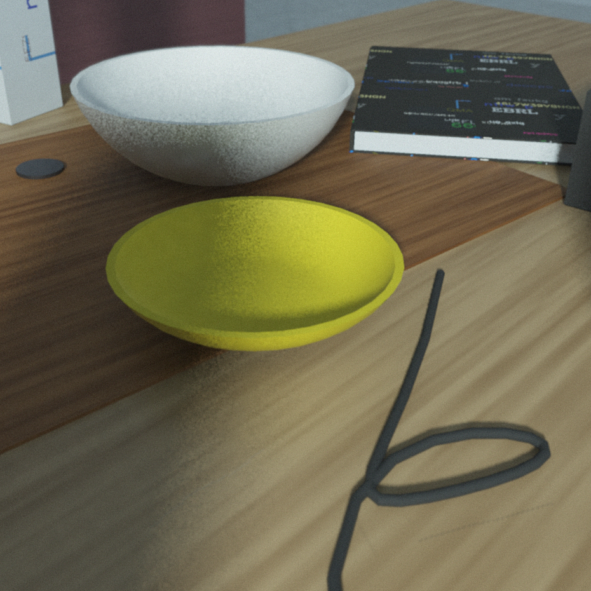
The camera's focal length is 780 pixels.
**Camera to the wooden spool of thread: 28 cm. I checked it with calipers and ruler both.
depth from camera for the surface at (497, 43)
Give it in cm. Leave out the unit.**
63.5

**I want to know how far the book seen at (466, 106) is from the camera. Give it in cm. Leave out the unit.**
44.3

